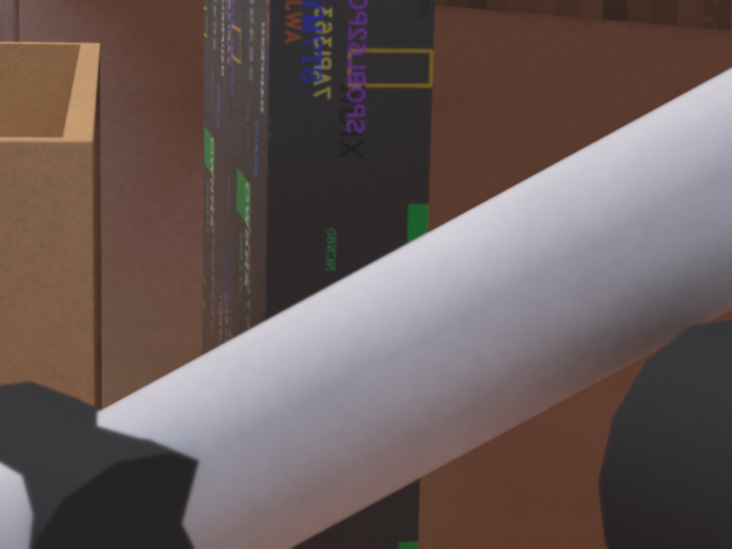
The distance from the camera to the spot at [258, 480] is 35.8 centimeters.
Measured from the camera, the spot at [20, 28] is 364.2 centimeters away.
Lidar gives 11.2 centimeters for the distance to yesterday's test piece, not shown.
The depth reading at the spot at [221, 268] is 68.3 centimeters.
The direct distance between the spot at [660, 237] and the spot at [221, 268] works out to 34.5 centimeters.
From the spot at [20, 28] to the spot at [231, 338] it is 309.5 centimeters.
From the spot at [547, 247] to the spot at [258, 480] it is 7.2 centimeters.
